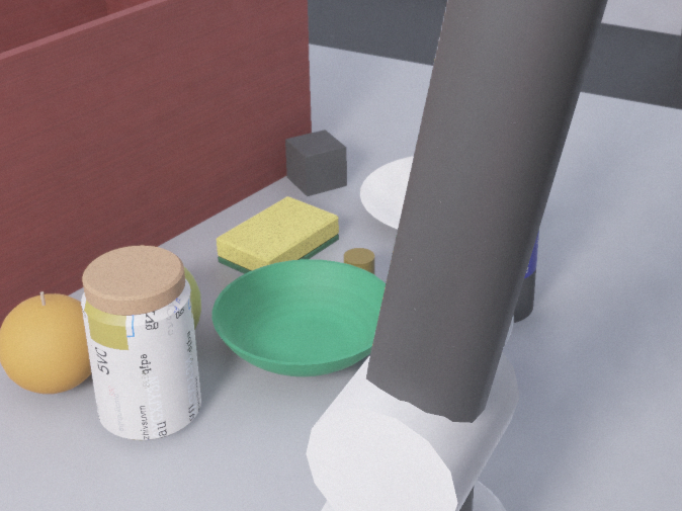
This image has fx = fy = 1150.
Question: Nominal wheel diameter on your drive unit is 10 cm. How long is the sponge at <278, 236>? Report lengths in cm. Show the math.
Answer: Distance ≈ 100.9 cm
Edge pixels: (231, 266), (325, 211)
Span in the image = √((325 − 231)² + (266 − 211)²) = 109 px
Physical span = distance × span in the image / focal length = 100.9 × 109 / 1150 = 9.6 cm
